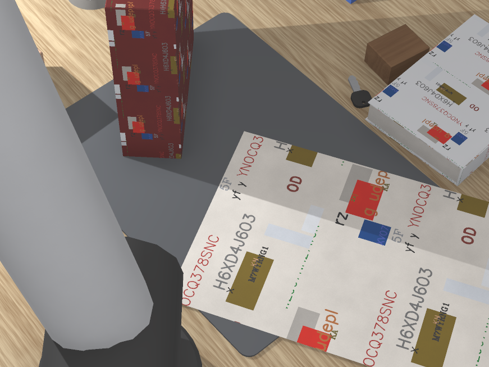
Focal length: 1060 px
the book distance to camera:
106.1 cm
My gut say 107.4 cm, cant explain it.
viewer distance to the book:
106.1 cm
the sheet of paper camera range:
98.6 cm
